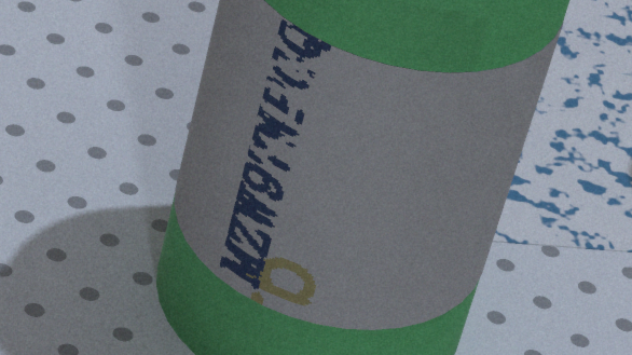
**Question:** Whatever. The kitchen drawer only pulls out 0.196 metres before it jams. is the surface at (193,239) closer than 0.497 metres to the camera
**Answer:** yes

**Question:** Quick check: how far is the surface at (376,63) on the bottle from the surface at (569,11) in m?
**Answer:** ~0.135 metres

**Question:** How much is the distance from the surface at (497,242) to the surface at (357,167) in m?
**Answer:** ~0.069 metres

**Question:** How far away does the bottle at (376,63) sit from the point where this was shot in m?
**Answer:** ~0.355 metres

